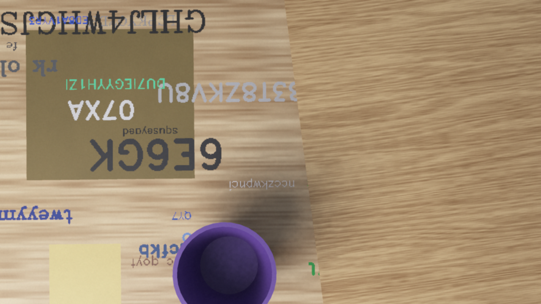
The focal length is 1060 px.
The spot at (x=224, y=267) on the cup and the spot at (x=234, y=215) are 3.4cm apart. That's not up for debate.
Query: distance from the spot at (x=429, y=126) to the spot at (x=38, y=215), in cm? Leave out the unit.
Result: 26.1
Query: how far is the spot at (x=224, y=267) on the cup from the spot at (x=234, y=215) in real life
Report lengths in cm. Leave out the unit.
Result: 3.4
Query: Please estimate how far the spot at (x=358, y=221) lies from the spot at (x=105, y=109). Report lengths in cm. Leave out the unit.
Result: 18
